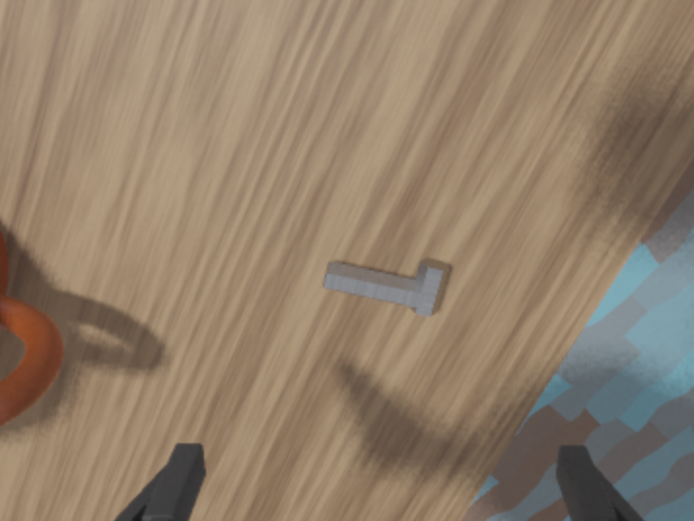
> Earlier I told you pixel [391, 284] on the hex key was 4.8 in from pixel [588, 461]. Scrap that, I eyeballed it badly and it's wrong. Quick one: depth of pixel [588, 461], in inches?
The z-distance from the camera to pixel [588, 461] is 5.8 in.
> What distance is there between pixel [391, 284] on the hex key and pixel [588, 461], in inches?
A straight line from pixel [391, 284] on the hex key to pixel [588, 461] would be 3.8 in long.
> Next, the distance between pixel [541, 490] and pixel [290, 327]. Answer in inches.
The segment joining pixel [541, 490] and pixel [290, 327] has a length of 4.5 in.
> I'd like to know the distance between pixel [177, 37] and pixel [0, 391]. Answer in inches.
The direct distance between pixel [177, 37] and pixel [0, 391] works out to 4.3 in.
